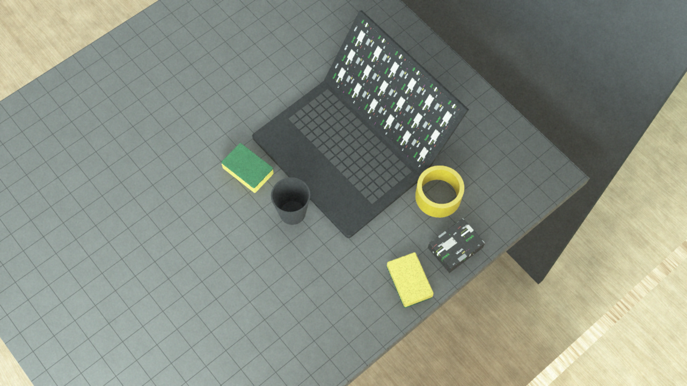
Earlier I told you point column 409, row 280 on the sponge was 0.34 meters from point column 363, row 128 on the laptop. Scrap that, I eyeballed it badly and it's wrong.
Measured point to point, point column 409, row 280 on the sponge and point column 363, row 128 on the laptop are 0.35 meters apart.
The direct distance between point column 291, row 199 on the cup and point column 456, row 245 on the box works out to 0.34 meters.
